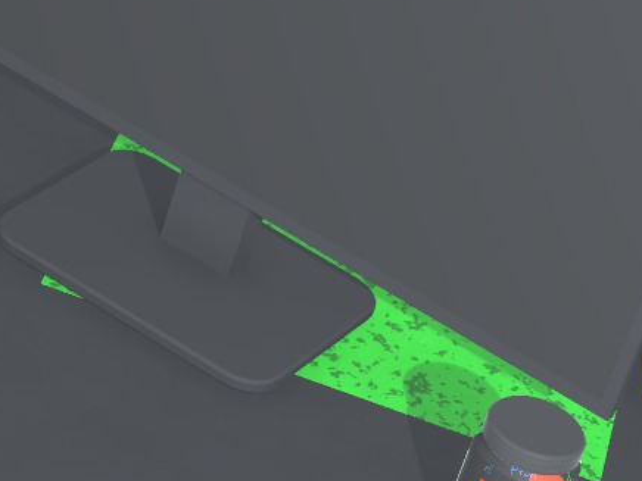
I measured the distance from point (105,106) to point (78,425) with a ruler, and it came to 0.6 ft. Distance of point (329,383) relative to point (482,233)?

0.4 ft

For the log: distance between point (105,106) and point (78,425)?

0.6 ft

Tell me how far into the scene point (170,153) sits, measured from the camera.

5.4 ft

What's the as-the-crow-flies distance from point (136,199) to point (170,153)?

0.2 ft

